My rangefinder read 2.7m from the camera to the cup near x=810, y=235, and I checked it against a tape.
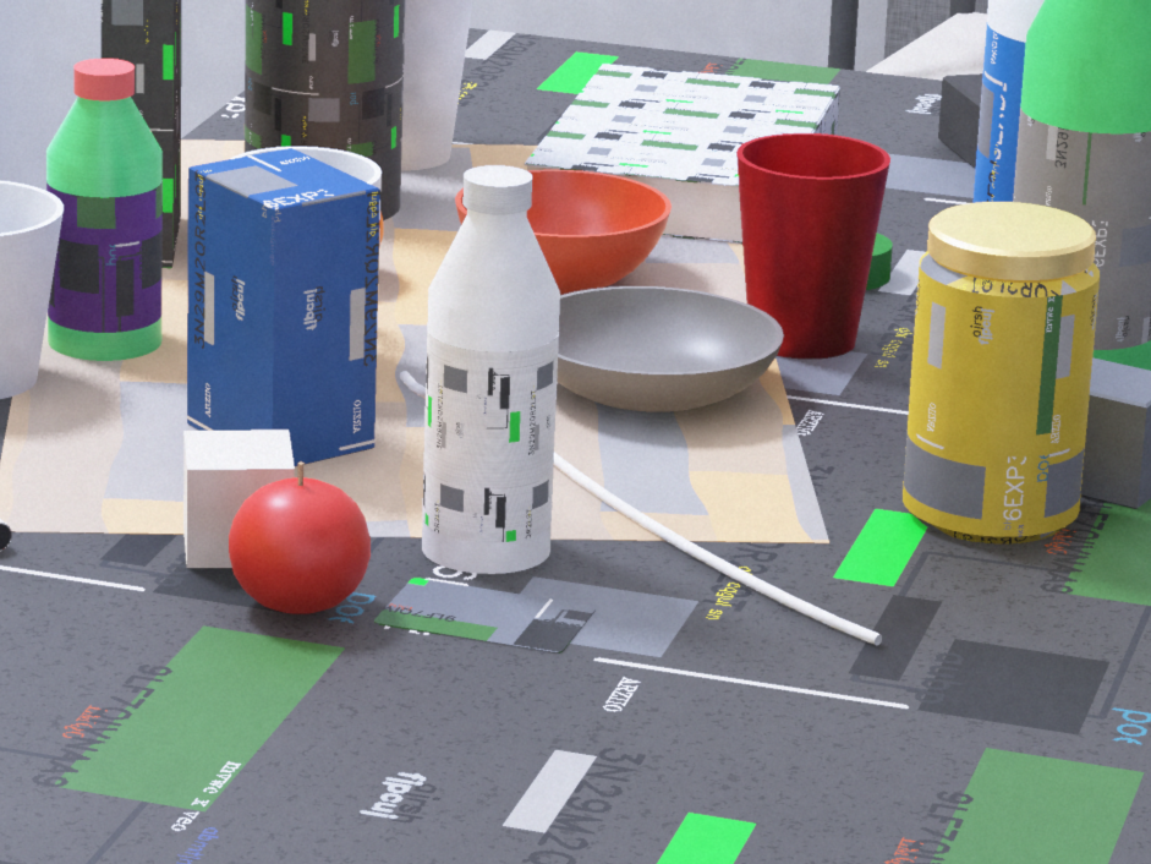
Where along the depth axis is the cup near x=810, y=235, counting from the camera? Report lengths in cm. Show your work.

Distance from the camera ≈ 270.0 cm (as stated)
So the depth is 270.0 cm.
